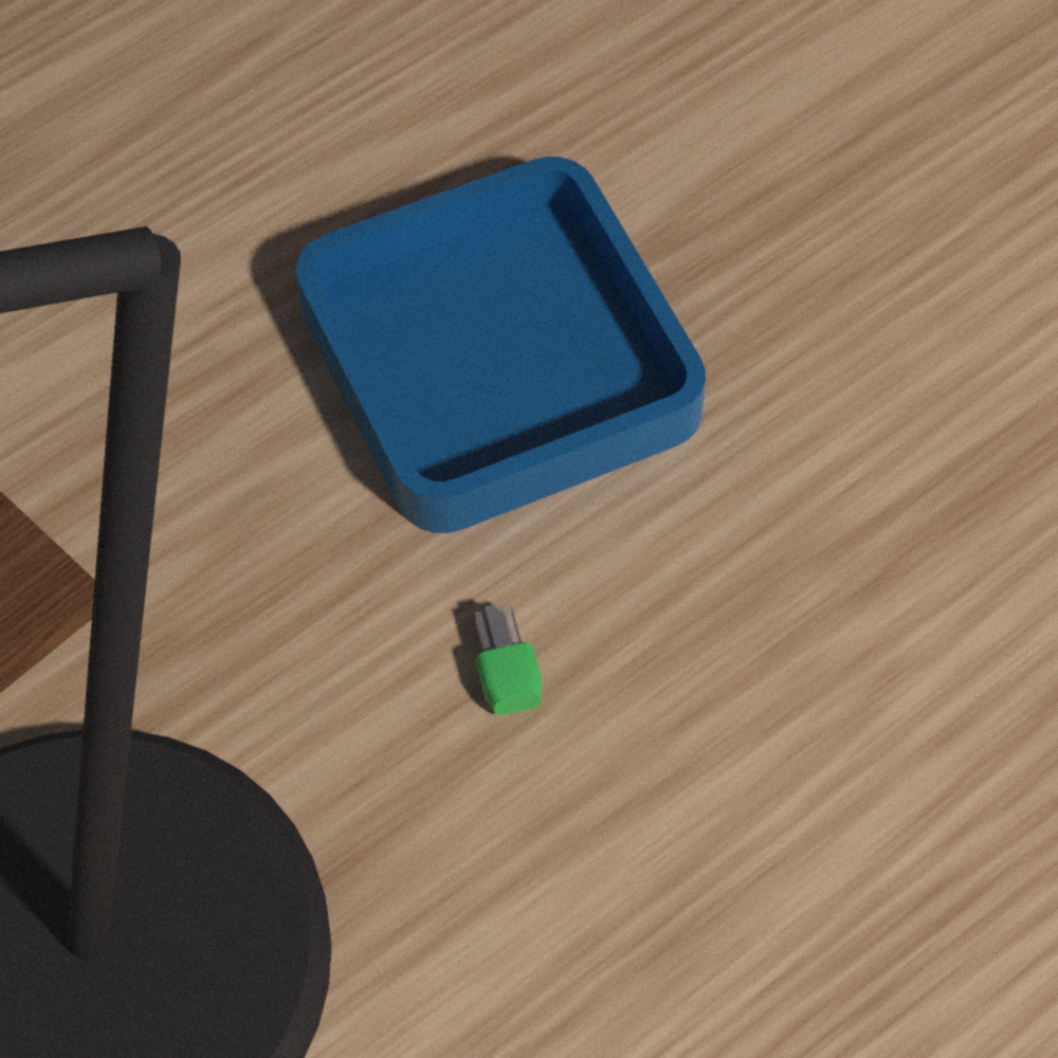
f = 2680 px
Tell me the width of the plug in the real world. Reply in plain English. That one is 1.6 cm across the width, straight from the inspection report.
From what you told me, 1.6 cm.
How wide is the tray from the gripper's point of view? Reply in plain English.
9.6 cm
